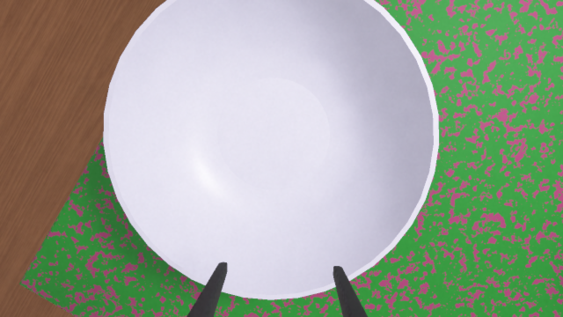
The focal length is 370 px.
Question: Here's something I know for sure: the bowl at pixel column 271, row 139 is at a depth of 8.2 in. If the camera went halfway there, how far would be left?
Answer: 4.1 in

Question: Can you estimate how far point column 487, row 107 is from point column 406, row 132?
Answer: 2.5 in

